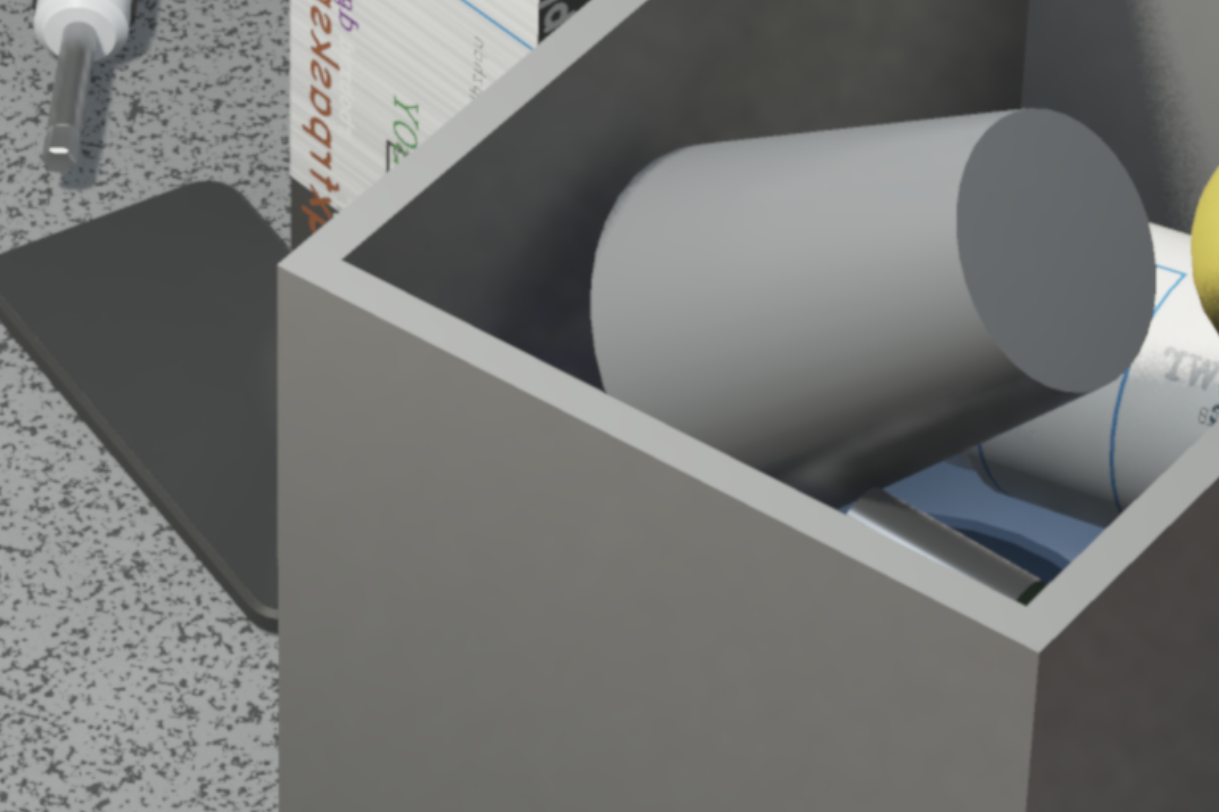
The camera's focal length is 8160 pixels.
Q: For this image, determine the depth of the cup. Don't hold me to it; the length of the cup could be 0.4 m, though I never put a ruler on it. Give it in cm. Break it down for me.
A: Physical span ≈ 12.7 cm
Opposite edges: (596, 346), (1156, 285)
Span in pixels = √((1156 - 596)² + (346 - 285)²) = 563 px
Depth = focal length × physical span / span in pixels = 8160 × 12.7 / 563 = 184.1 cm
